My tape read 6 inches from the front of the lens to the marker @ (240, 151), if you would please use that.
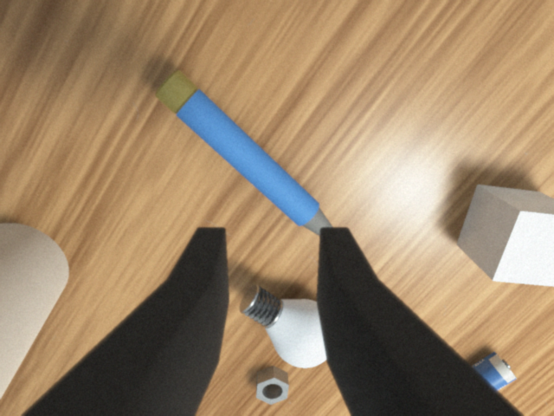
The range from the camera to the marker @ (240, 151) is 6 inches.
